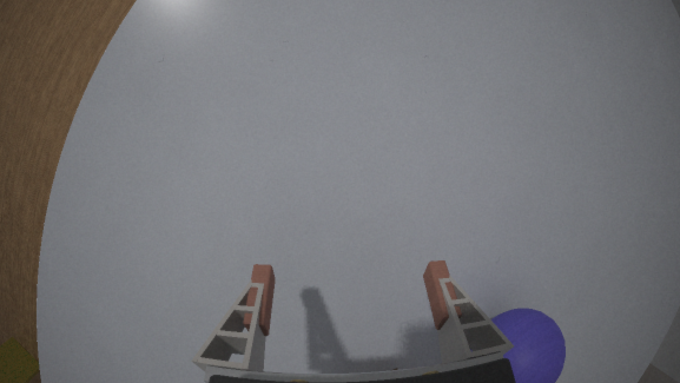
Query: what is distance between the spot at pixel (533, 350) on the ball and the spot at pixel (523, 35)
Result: About 7.6 inches
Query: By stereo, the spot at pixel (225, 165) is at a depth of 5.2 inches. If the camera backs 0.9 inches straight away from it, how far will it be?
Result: 6.1 inches
